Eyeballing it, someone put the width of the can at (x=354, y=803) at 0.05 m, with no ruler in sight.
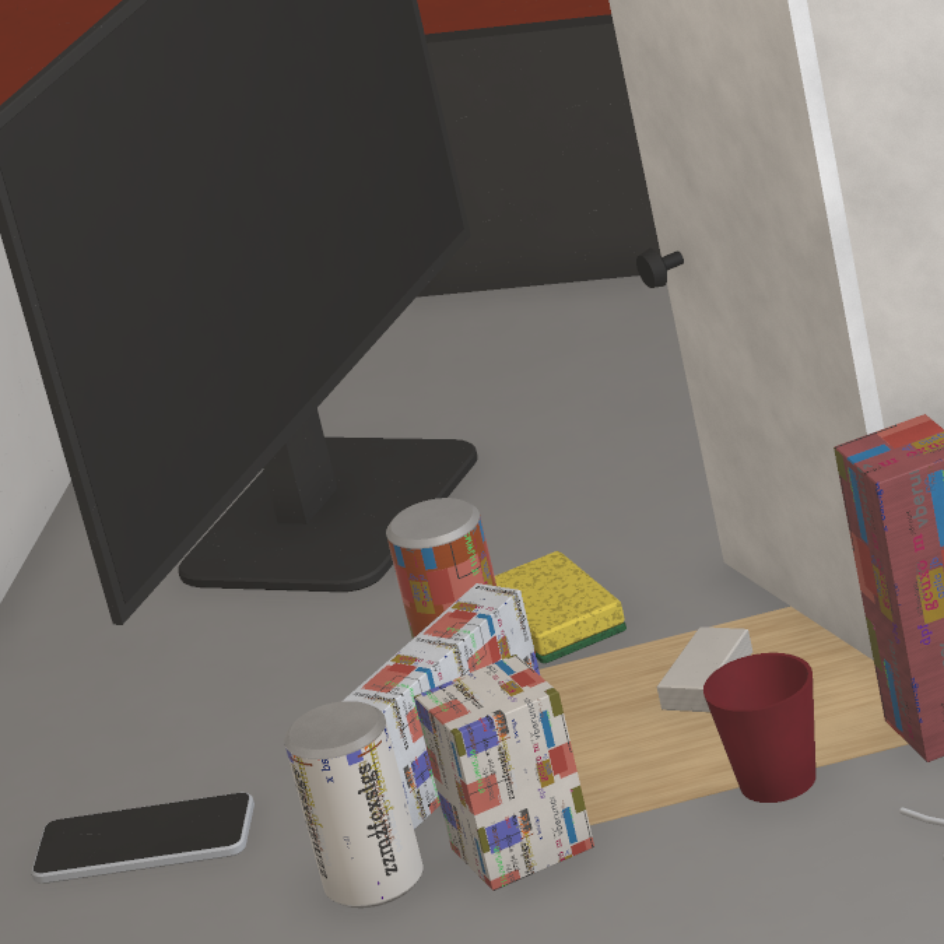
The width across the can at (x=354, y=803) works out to 0.06 m.
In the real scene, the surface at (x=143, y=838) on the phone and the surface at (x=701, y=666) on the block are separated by 0.39 m, point to point.
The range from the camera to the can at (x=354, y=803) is 2.7 m.
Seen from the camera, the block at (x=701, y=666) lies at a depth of 2.9 m.
